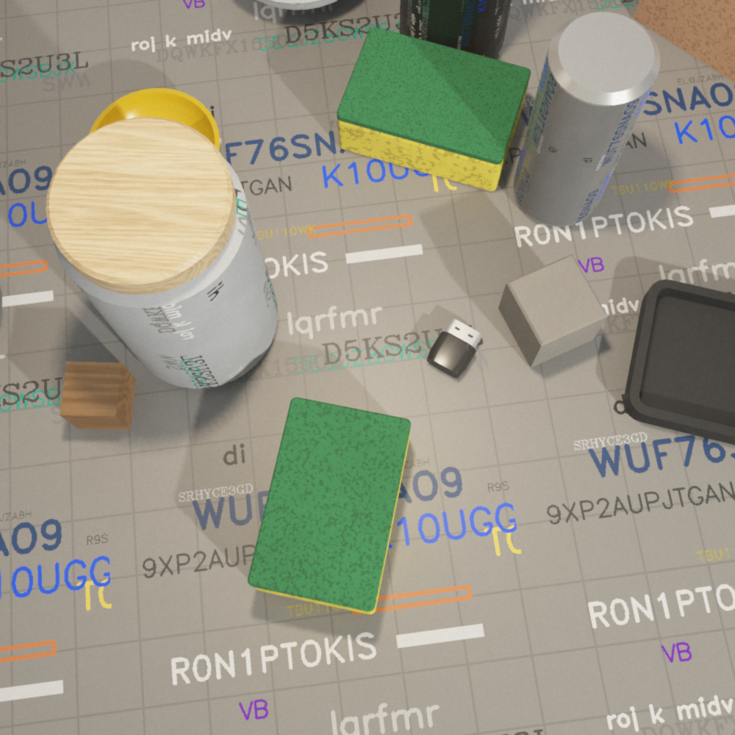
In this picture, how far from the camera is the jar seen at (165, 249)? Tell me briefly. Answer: The camera is 387mm from the jar seen at (165, 249).
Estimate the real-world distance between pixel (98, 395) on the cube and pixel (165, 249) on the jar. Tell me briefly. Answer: The distance is about 139mm.
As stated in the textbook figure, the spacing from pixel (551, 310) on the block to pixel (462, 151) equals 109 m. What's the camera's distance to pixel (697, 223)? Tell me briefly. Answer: Close to 551mm.
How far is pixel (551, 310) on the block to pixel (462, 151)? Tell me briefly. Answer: About 109mm, going by the photo. Is 109 m a typo?
